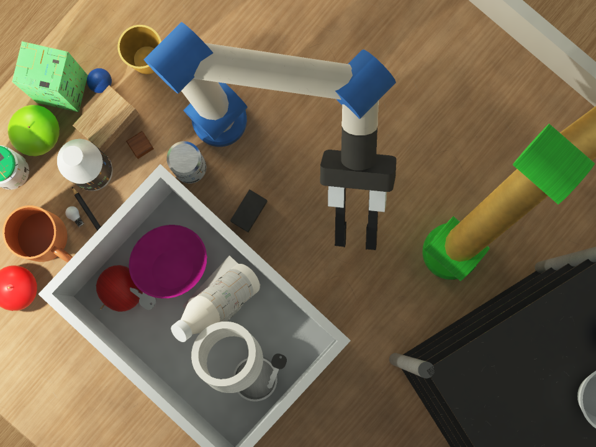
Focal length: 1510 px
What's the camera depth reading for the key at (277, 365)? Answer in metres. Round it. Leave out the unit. 2.3
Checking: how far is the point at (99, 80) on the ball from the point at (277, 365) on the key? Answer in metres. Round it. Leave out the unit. 0.5
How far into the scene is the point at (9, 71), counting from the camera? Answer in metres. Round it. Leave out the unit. 3.2
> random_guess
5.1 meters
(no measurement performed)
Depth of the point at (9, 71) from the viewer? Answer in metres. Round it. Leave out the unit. 3.2
